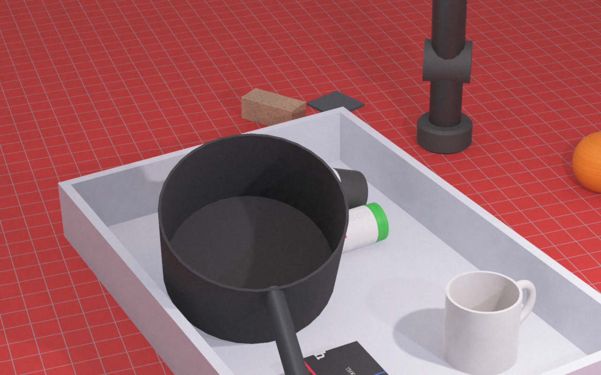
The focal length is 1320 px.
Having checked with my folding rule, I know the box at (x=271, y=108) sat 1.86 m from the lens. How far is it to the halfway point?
0.93 m
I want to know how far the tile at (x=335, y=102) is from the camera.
1.93 m
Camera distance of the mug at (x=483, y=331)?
1.34 m
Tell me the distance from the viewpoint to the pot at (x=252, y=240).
1.5 m
